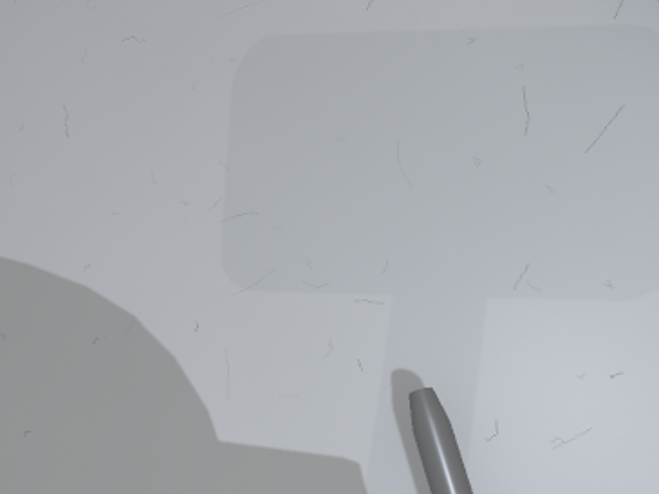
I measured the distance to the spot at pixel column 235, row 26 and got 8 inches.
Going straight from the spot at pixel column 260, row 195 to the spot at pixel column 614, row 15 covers 4 inches.
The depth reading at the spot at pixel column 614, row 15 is 7 inches.
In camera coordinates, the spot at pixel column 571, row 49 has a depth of 7 inches.
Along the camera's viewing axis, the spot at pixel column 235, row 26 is 8 inches out.
